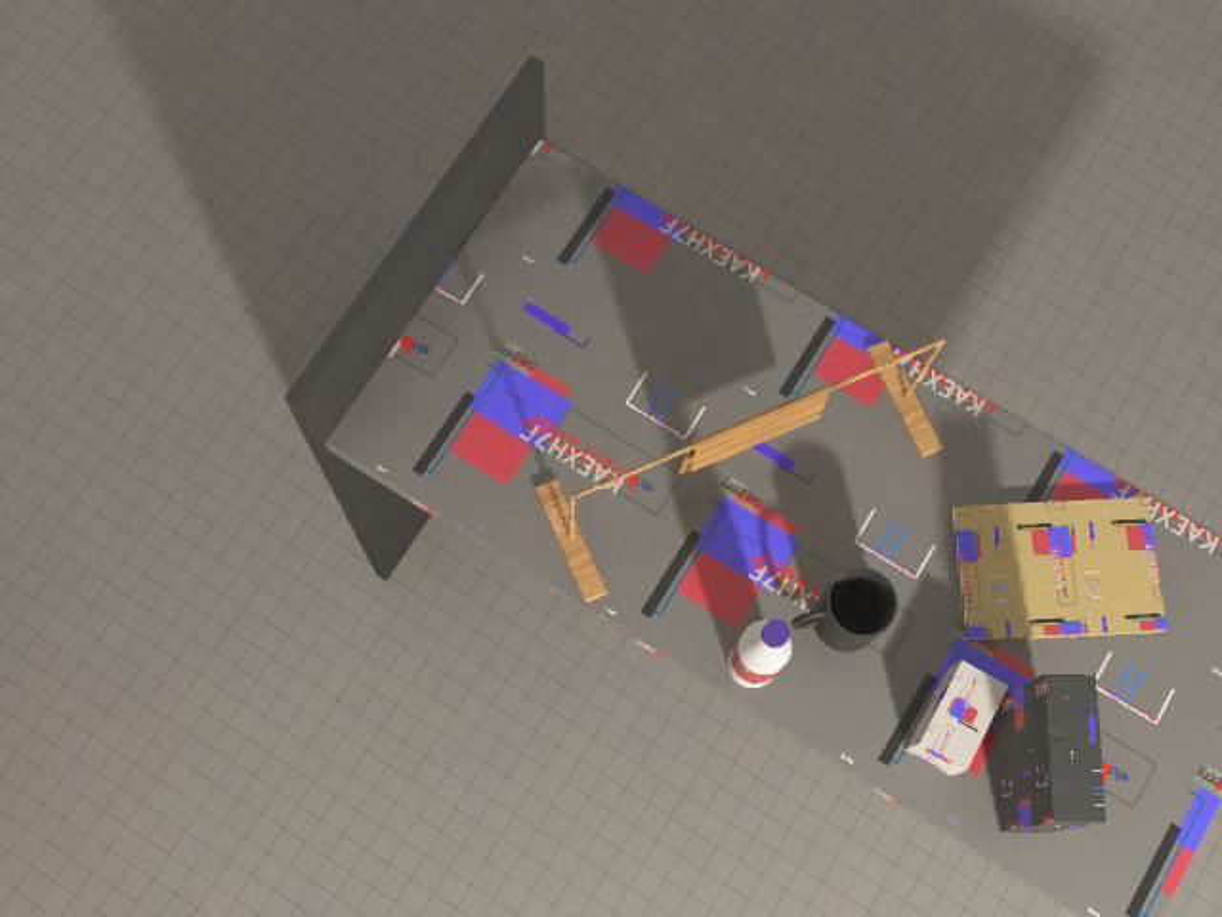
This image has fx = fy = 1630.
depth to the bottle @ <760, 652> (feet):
6
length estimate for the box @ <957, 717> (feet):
0.4
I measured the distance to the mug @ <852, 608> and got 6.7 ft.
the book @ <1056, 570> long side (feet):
0.8
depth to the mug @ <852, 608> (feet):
6.7
